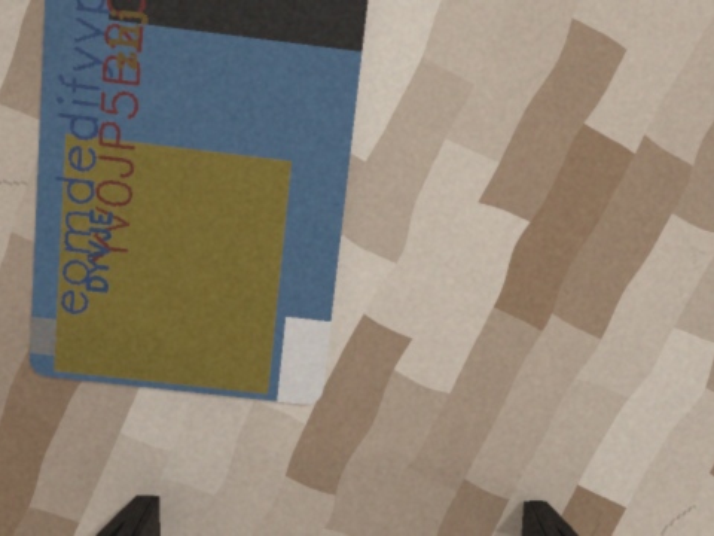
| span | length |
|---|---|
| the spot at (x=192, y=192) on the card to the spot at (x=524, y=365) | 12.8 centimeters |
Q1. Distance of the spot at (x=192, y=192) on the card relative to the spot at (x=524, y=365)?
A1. 12.8 centimeters

